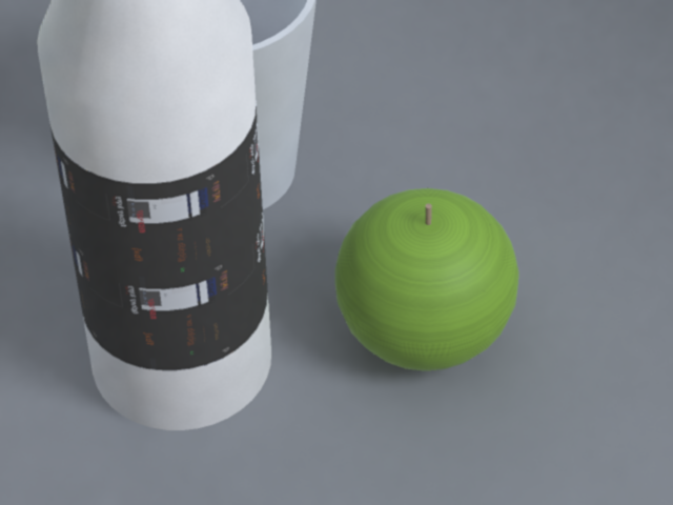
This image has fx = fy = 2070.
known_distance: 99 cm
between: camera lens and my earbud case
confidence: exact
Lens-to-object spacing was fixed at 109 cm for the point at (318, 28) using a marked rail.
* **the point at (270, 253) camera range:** 99 cm
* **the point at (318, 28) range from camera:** 109 cm
